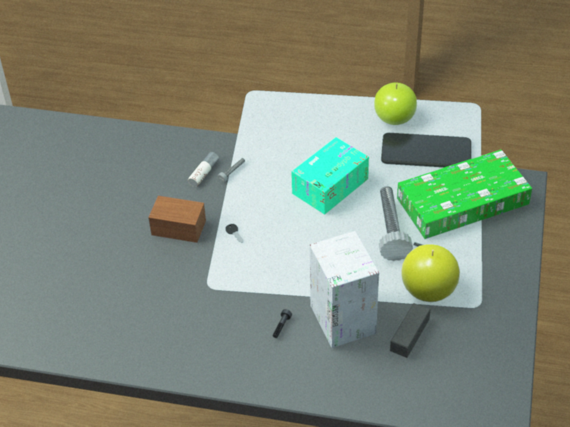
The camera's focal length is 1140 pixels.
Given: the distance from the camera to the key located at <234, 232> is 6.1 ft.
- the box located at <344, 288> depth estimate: 5.3 ft
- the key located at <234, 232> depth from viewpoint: 6.1 ft
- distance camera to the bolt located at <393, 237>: 5.8 ft
